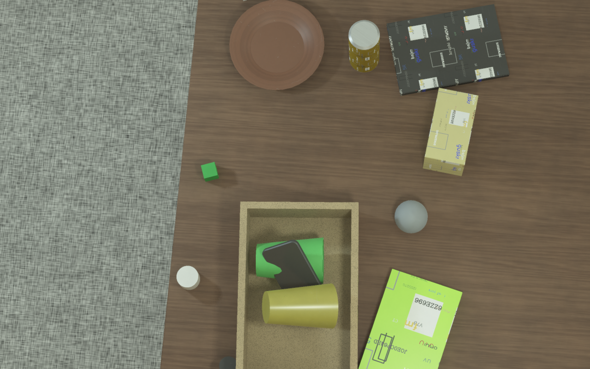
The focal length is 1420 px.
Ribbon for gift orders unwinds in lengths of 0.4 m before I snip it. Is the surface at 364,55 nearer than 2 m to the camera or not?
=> no
